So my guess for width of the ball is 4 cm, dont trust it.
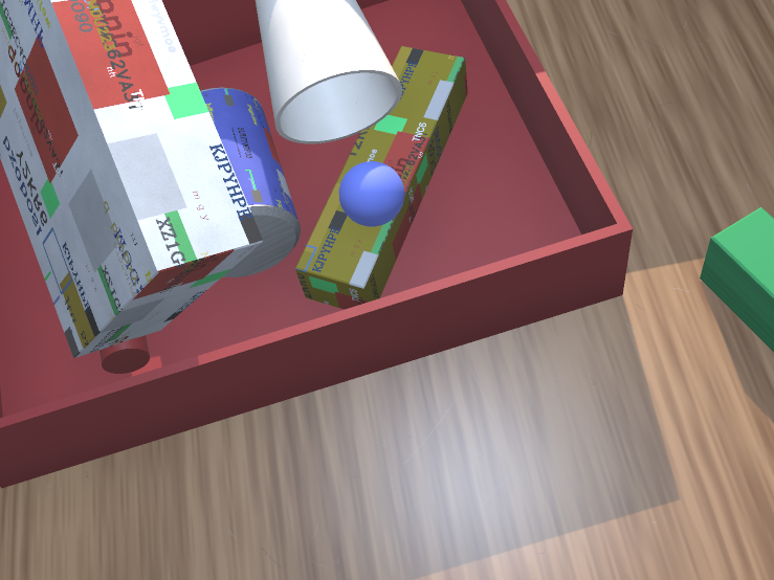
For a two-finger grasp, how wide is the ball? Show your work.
Distance from the camera ≈ 62.1 cm
Endpoints: (339, 193), (403, 193)
Span in pixels = 403 - 339 = 64 px
Focal length ≈ 1040 px
Physical span = distance from the camera · span in pixels / focal length = 62.1 · 64 / 1040 = 3.8 cm
